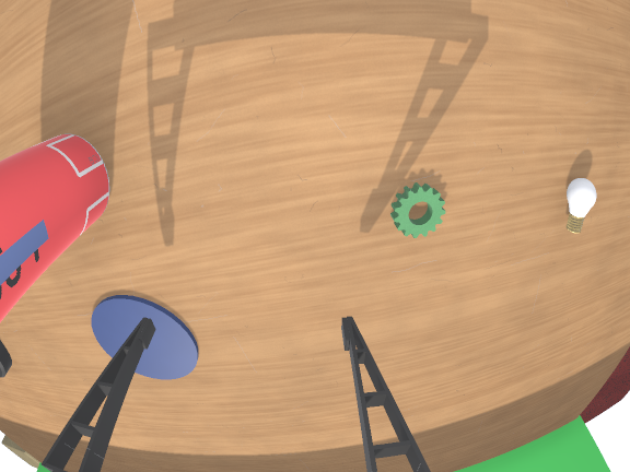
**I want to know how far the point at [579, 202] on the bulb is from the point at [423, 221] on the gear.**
I'd say 4.2 inches.

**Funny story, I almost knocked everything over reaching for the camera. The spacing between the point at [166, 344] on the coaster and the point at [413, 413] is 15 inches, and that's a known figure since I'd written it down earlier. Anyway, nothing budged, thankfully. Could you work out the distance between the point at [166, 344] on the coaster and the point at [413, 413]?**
It comes to 15 inches.

